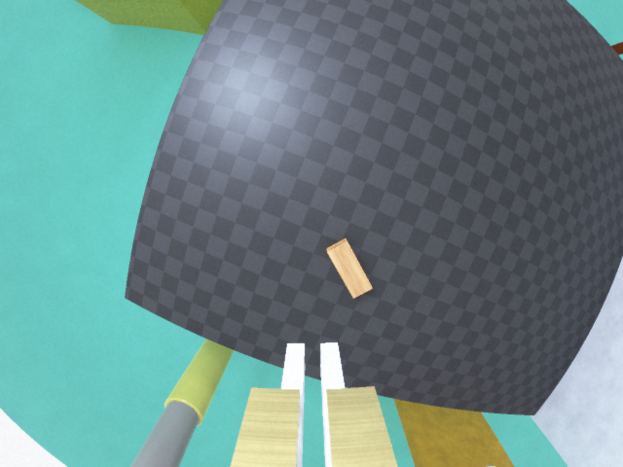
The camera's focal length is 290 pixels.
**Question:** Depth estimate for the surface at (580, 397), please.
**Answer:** Roughly 40 centimetres

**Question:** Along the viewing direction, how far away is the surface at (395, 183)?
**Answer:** Roughly 41 centimetres

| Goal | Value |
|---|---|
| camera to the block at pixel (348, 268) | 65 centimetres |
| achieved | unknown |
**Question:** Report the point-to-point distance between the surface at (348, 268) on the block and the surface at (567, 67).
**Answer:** Roughly 61 centimetres

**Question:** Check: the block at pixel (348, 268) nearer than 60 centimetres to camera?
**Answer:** Yes

